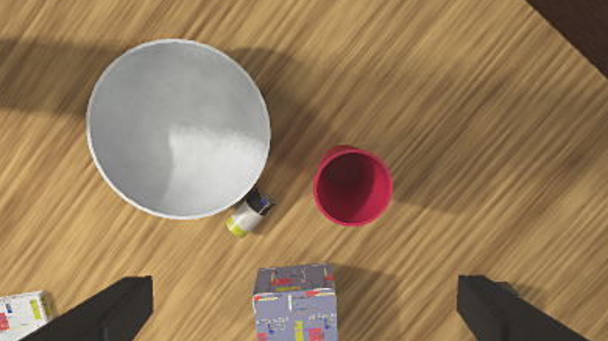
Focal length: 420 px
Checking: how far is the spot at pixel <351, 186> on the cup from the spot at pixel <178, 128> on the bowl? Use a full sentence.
The direct distance between the spot at pixel <351, 186> on the cup and the spot at pixel <178, 128> on the bowl works out to 191 mm.
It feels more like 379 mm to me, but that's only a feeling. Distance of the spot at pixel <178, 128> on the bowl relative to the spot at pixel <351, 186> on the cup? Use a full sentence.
The vector from the spot at pixel <351, 186> on the cup to the spot at pixel <178, 128> on the bowl has a length of 191 mm.
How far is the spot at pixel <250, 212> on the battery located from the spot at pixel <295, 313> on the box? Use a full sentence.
Taking depth into account, the spot at pixel <250, 212> on the battery and the spot at pixel <295, 313> on the box are 111 mm apart.
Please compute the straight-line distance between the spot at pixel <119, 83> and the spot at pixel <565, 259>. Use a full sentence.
Measured in 3D, the distance from the spot at pixel <119, 83> to the spot at pixel <565, 259> is 515 mm.
